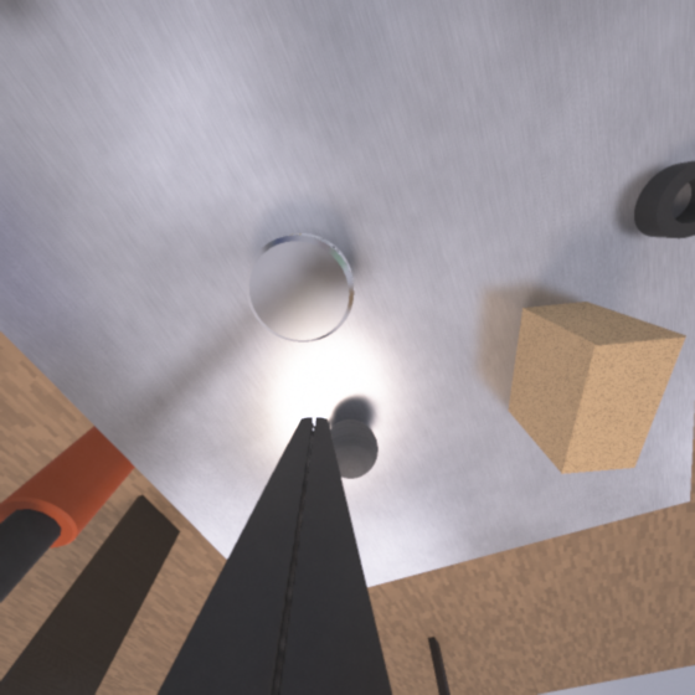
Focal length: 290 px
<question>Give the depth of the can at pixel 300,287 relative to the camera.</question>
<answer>~22.4 cm</answer>
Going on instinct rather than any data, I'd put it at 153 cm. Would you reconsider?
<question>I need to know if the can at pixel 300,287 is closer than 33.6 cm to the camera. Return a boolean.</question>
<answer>True</answer>
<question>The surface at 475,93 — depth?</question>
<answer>~20.5 cm</answer>
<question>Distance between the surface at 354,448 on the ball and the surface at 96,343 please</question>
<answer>~26.5 cm</answer>
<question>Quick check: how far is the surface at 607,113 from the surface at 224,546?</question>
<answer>~60 cm</answer>
